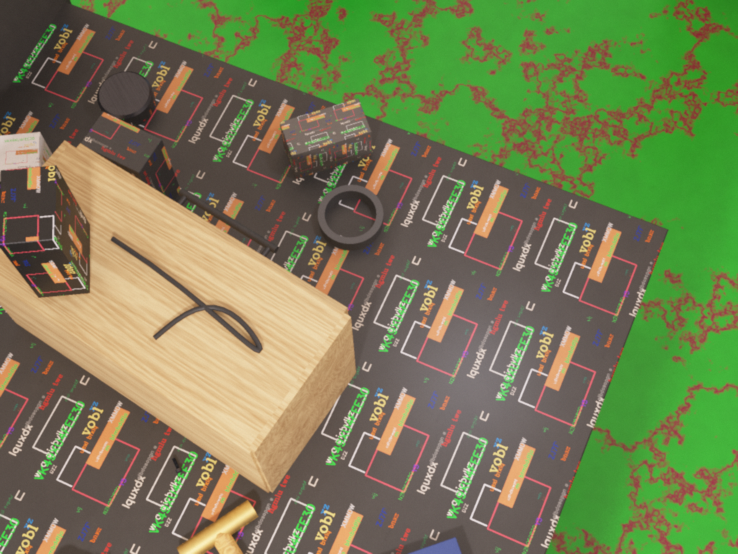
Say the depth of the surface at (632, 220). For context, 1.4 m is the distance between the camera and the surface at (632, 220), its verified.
1.4 m.
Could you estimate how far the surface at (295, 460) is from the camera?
1.29 m.
